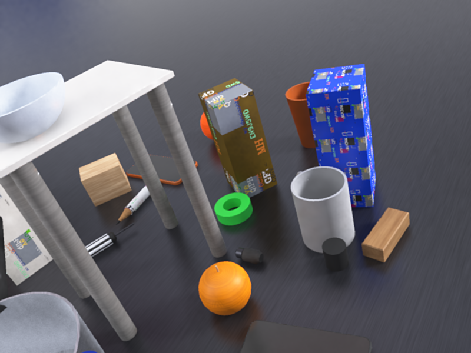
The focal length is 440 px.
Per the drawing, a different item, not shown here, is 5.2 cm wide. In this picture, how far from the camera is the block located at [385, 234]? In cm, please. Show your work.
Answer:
Real span ≈ 3.5 cm
Opposite edges: (374, 226), (397, 241)
Span in pixels = √((397 - 374)² + (241 - 226)²) = 27 px
Depth = focal length × real span / span in pixels = 440 × 3.5 / 27 = 57.0 cm
